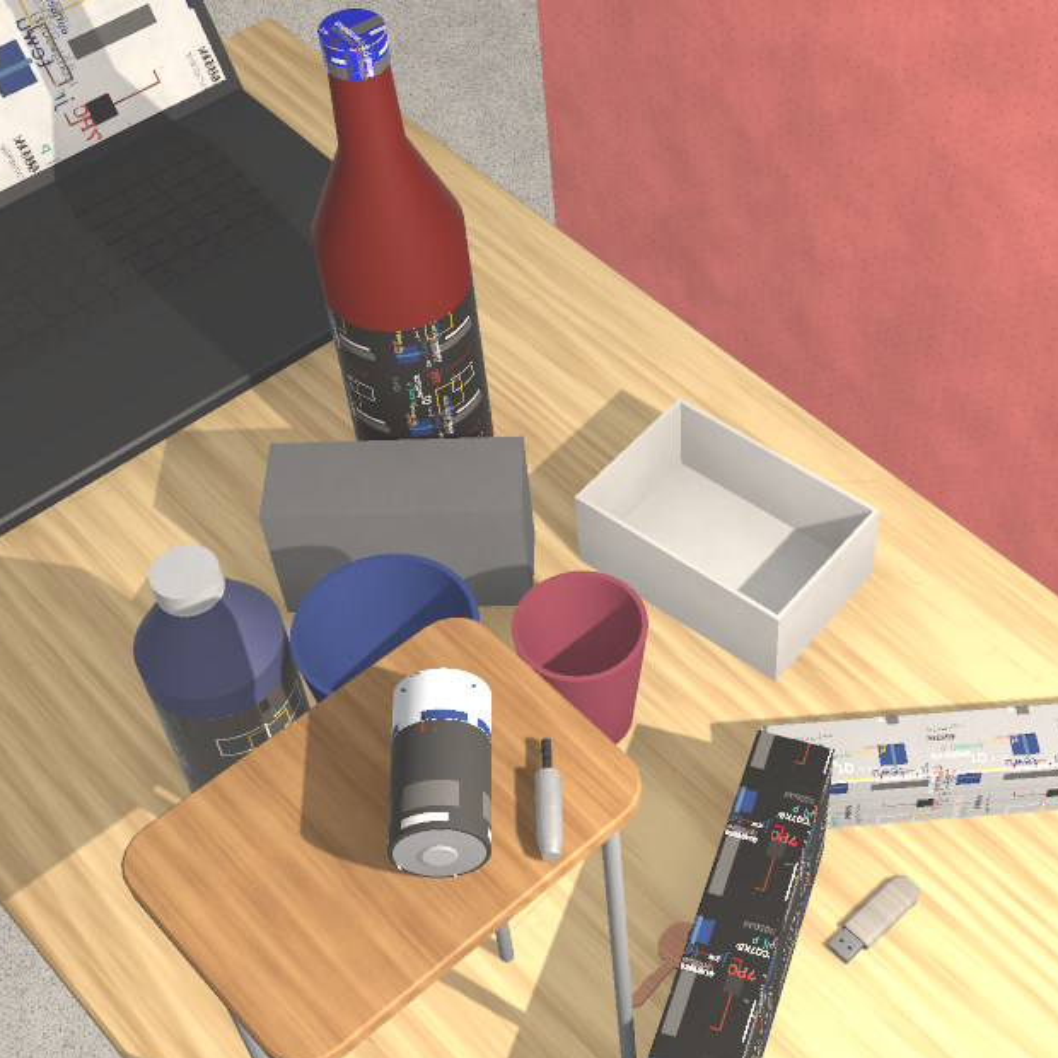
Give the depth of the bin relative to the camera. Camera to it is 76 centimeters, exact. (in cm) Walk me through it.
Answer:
Depth = 76.0 cm (as stated)
So the depth is 76.0 cm.
